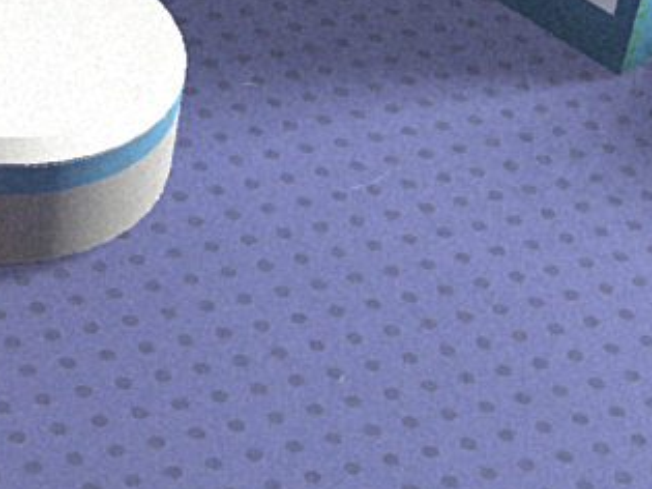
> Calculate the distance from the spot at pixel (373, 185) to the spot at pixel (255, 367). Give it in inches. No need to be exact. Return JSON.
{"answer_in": 3}
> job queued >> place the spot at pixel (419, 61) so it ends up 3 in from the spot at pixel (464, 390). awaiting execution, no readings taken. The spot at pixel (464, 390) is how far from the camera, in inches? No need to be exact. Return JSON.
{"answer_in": 24}
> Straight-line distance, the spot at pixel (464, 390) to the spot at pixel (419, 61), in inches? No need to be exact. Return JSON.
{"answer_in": 5}
